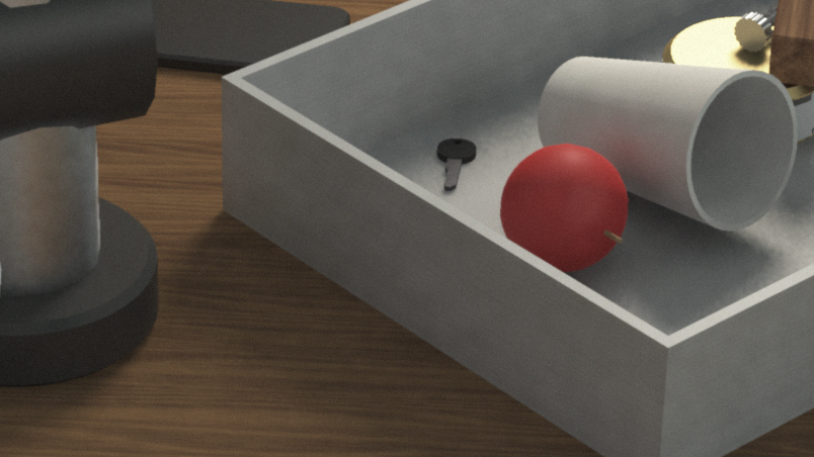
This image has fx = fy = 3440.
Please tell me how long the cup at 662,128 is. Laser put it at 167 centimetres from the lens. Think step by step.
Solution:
Distance ≈ 167.0 cm (from the question)
Endpoints: (539, 133), (795, 154)
Apparent size = √((795 − 539)² + (154 − 133)²) = 257 px
Real size = distance × apparent size ÷ focal length = 167.0 × 257 ÷ 3440 = 12.5 cm
